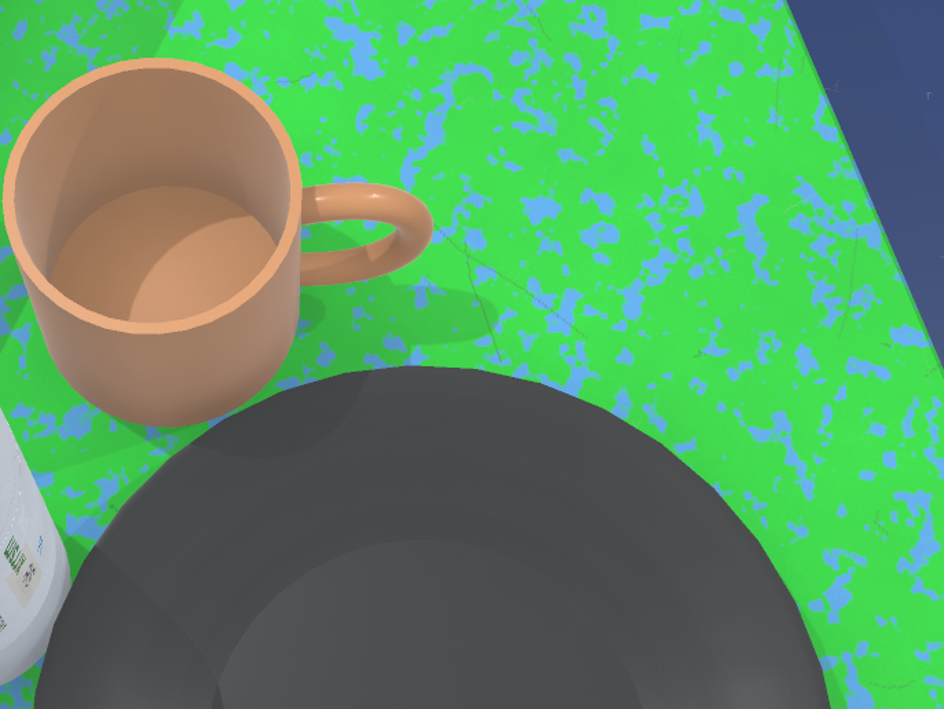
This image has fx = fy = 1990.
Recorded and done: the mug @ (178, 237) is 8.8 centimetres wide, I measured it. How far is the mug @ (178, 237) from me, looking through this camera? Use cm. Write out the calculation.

Real span = 8.8 cm (your figure)
Edges: (44, 338), (286, 132)
Span in the image = √((286 − 44)² + (338 − 132)²) = 318 px
Depth = focal length × real span / span in the image = 1990 × 8.8 / 318 = 55.1 cm
